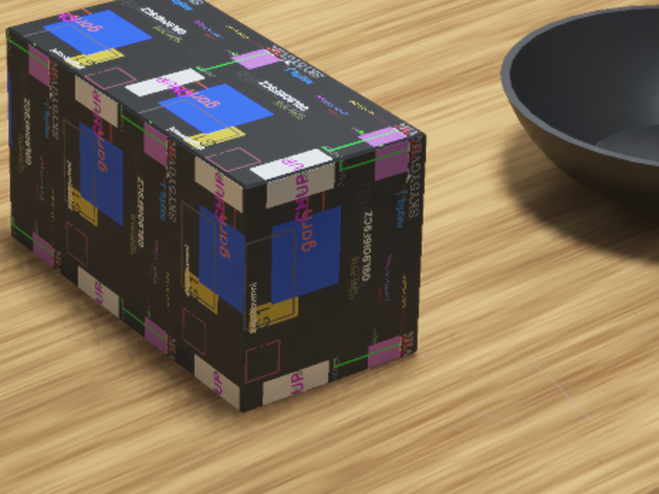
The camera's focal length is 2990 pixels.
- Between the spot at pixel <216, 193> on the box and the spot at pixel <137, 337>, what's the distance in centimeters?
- The Euclidean distance from the spot at pixel <216, 193> on the box to the spot at pixel <137, 337> measures 7.6 cm.
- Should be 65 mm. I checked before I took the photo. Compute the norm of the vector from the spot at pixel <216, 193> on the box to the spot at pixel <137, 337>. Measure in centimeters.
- The direct distance between the spot at pixel <216, 193> on the box and the spot at pixel <137, 337> works out to 6.5 cm.
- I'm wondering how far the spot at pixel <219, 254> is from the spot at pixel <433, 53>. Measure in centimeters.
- In the real scene, the spot at pixel <433, 53> and the spot at pixel <219, 254> are separated by 21.9 cm, point to point.
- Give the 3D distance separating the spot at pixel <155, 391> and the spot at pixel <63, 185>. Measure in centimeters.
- The vector from the spot at pixel <155, 391> to the spot at pixel <63, 185> has a length of 6.8 cm.
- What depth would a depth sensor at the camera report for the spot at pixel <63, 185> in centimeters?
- The distance between the lens and the spot at pixel <63, 185> is 77.1 cm.
